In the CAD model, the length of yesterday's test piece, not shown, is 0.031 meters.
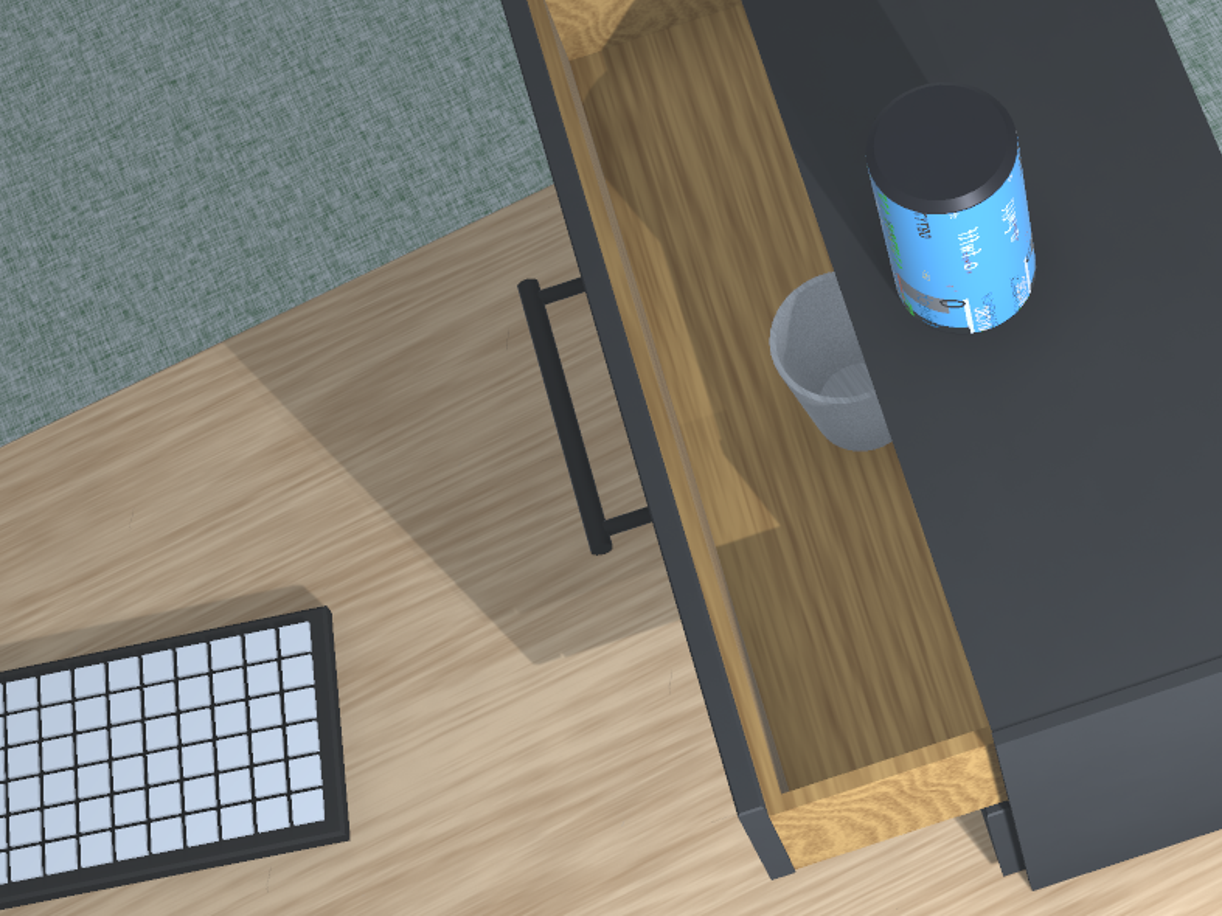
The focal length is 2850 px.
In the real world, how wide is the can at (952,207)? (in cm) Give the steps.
Distance from the camera ≈ 124.3 cm
Endpoints: (881, 219), (1026, 197)
Span in the image = √((1026 - 881)² + (219 - 197)²) = 147 px
Real span = distance from the camera · span in the image / focal length = 124.3 · 147 / 2850 = 6.4 cm
